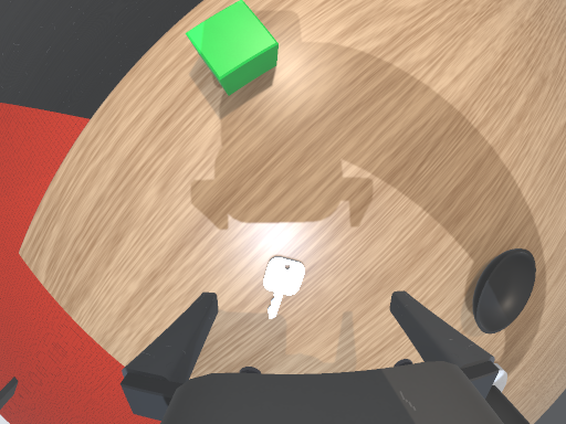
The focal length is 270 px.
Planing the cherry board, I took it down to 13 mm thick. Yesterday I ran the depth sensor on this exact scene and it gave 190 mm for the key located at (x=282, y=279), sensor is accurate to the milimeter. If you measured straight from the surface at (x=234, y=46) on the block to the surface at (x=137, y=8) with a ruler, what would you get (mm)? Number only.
500

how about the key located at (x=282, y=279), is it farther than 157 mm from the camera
Yes

